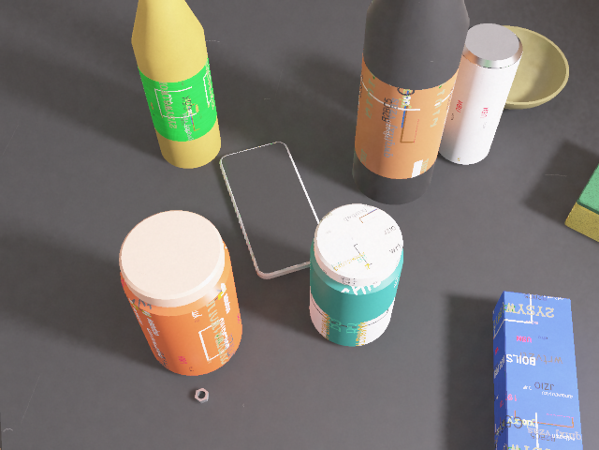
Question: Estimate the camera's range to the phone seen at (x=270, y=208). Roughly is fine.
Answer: Its depth is about 64 centimeters.

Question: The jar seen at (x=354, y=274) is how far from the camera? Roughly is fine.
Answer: The depth is 47 centimeters.

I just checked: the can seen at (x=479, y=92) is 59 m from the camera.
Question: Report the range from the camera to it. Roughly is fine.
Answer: Roughly 59 centimeters. The 59 m figure must have the wrong number or unit.

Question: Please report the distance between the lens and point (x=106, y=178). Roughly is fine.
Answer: It's 67 centimeters away.

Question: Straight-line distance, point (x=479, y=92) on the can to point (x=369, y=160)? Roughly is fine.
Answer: Somewhere around 11 centimeters.

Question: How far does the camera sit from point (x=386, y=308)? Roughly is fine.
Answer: Looks like 53 centimeters.

